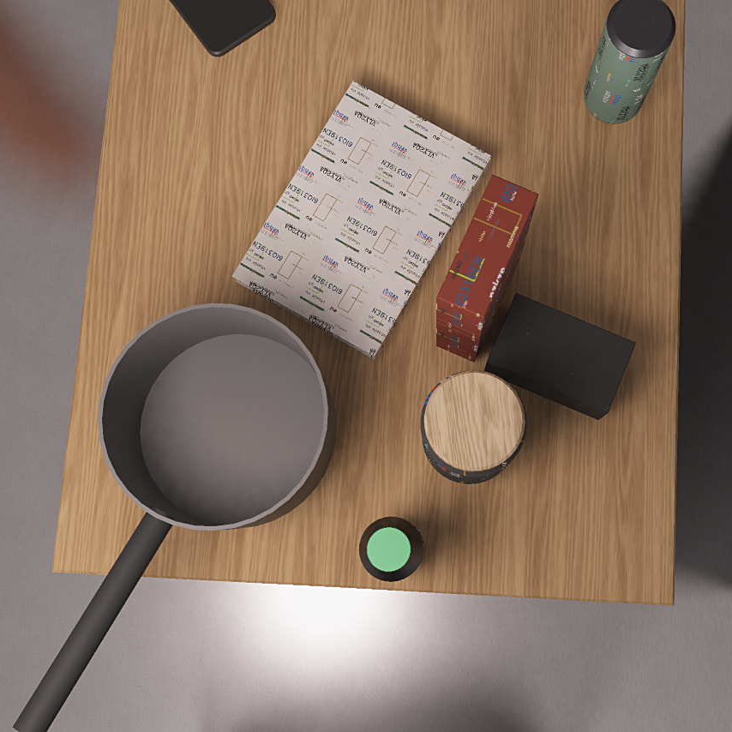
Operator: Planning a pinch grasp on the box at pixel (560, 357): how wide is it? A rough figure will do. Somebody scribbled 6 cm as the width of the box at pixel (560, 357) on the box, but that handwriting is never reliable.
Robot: roughly 7 cm
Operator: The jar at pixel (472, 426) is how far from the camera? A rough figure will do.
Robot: roughly 74 cm
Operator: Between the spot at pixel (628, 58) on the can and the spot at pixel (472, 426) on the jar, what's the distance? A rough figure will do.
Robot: roughly 31 cm
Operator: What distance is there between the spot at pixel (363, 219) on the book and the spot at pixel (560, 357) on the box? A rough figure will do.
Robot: roughly 21 cm
